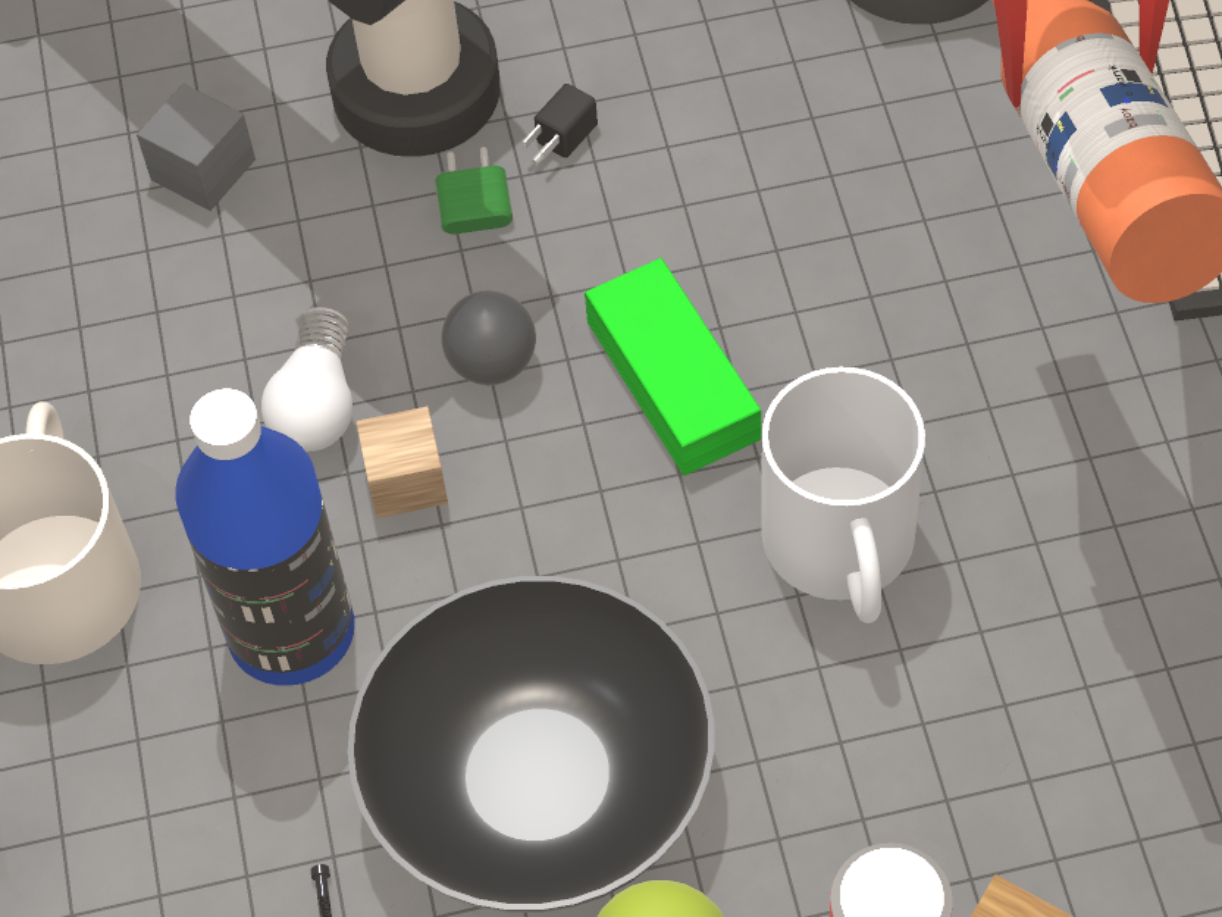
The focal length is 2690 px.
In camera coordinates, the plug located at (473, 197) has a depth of 1.51 meters.
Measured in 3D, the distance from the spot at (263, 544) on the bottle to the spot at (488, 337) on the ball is 0.22 meters.
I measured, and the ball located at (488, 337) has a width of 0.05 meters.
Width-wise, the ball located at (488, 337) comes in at 0.05 meters.
